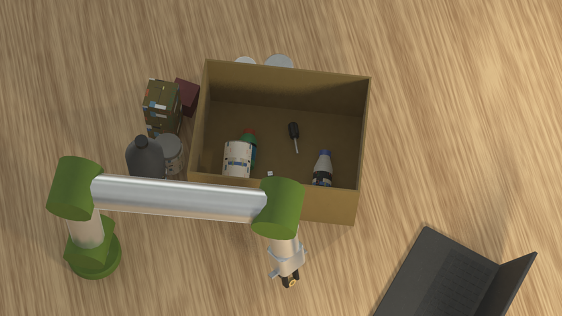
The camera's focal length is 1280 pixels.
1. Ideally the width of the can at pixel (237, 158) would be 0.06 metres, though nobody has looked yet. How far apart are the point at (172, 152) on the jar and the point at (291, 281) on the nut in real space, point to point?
0.43 metres.
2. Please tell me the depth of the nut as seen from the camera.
2.98 metres.
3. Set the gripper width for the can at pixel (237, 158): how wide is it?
0.07 metres.
